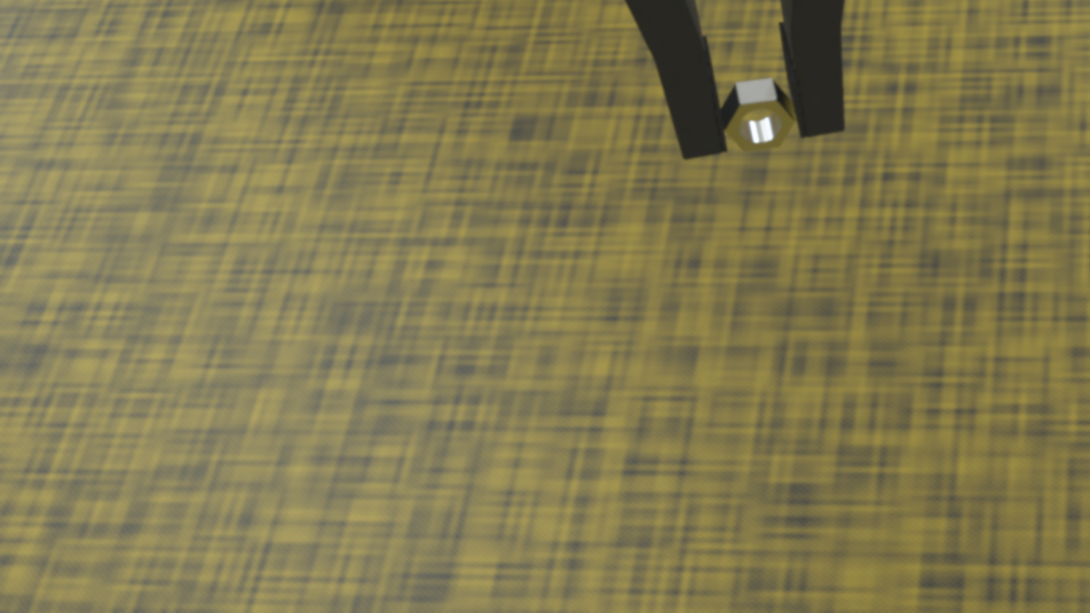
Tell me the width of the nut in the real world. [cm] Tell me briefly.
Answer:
Around 1.4 centimetres across.
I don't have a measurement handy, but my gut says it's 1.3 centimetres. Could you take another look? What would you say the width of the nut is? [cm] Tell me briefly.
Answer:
The nut: about 1.4 centimetres.
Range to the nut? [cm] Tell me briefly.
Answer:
Depth: 56.1 centimetres.
